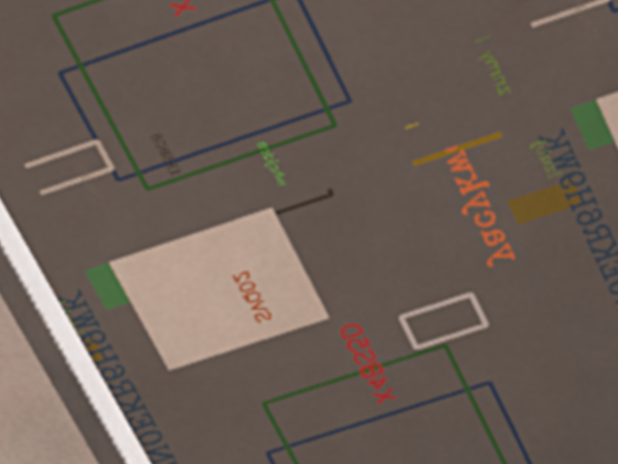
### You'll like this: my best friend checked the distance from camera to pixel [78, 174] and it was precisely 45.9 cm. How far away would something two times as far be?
91.8 cm

